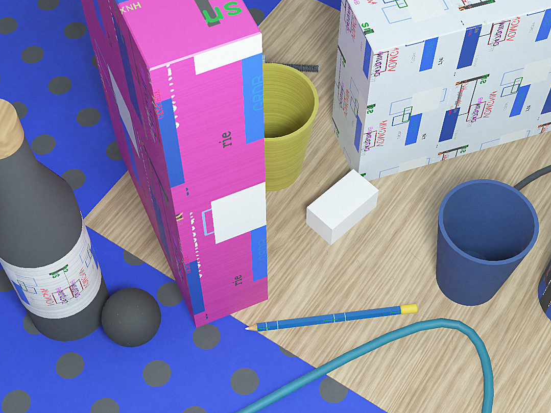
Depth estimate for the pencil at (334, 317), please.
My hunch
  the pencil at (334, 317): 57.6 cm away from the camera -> 69 cm.
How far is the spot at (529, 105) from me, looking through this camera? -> 74.2 cm.
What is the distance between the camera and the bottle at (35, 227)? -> 56.3 cm.
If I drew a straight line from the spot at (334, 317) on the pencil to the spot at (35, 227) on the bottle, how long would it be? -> 23.7 cm.
